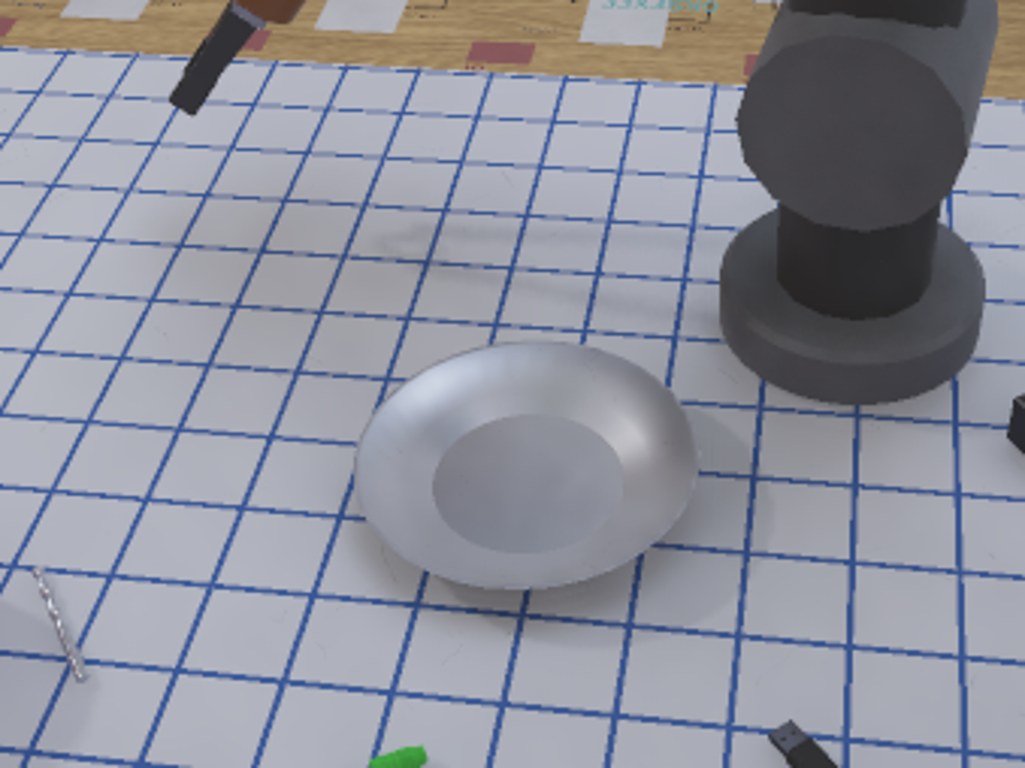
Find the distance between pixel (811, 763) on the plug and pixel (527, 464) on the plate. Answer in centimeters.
20.9 cm

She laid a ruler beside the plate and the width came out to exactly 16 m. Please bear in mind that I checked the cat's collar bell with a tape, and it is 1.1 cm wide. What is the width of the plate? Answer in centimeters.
About 15.9 cm, going by the photo. Is 16 m a typo?

